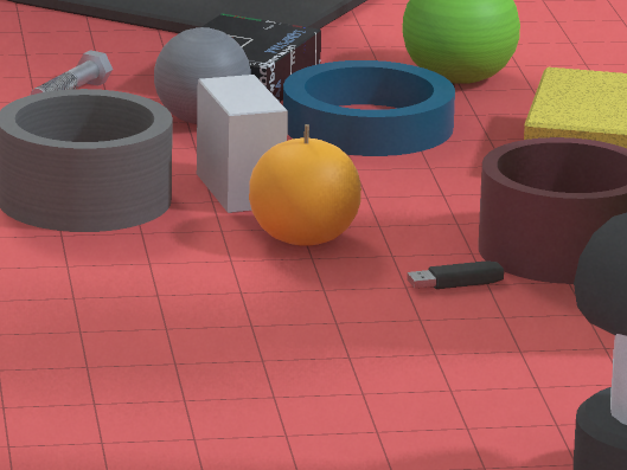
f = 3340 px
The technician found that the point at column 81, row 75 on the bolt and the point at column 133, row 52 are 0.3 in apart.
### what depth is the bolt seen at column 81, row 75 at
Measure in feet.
6.6 feet.

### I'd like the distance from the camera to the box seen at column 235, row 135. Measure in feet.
5.9 feet.

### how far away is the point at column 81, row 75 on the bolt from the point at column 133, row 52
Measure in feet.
That 0.3 in doesn't fit this picture. I'd estimate 0.3 feet.

